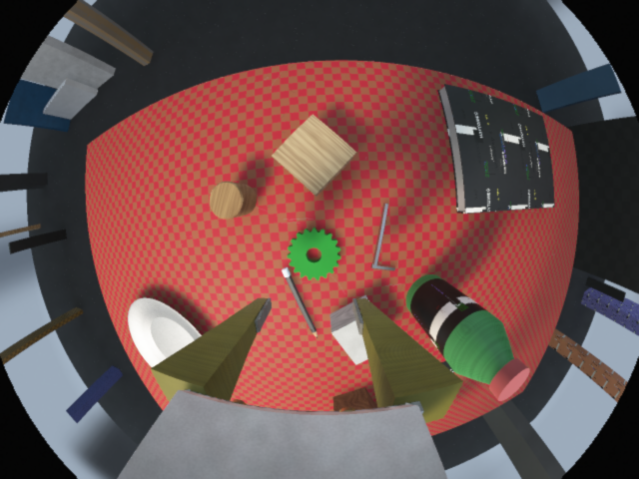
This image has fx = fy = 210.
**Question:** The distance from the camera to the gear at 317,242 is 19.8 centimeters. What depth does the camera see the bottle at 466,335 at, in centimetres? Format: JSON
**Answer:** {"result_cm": 11.1}

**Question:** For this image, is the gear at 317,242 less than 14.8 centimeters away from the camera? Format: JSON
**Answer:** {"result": false}

